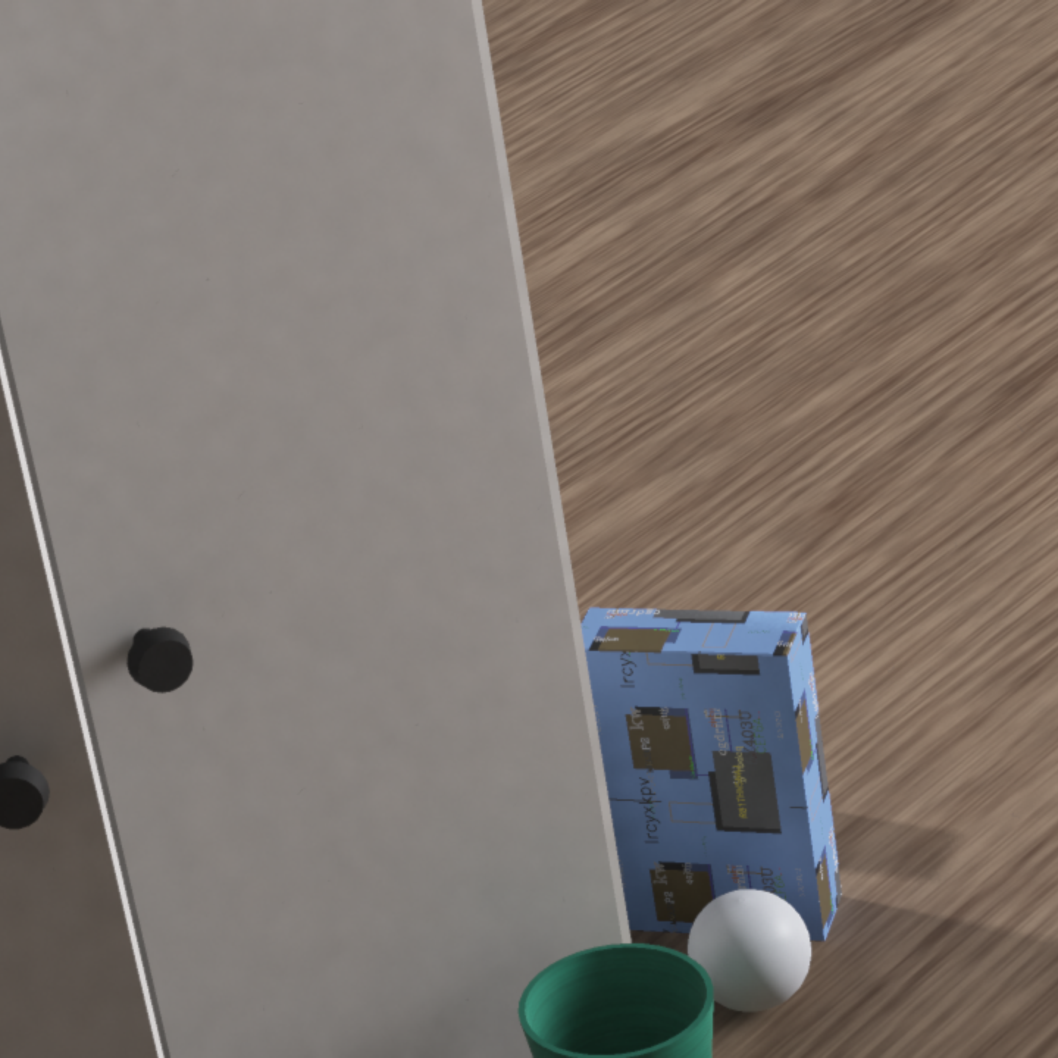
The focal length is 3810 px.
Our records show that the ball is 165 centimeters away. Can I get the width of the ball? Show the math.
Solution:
Depth = 165.0 cm (your figure)
Opposite edges: (708, 973), (802, 920)
Size in the image = √((802 - 708)² + (973 - 920)²) = 108 px
Physical size = depth · size in the image / focal length = 165.0 · 108 / 3810 = 4.7 cm
